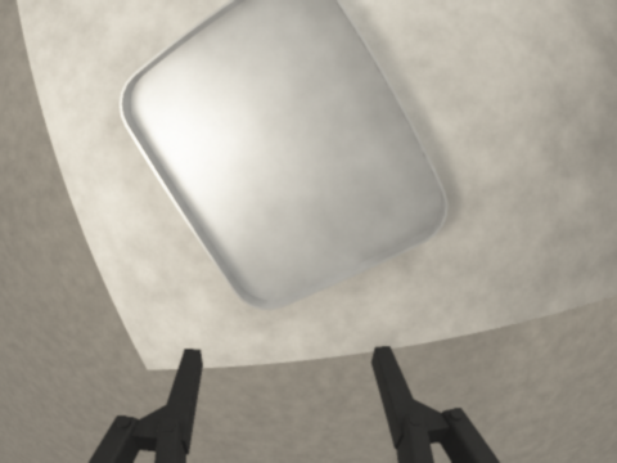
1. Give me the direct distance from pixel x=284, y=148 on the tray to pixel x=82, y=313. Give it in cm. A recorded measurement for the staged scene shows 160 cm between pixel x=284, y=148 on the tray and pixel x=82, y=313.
160
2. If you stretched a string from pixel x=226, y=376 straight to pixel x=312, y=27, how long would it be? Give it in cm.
152.7
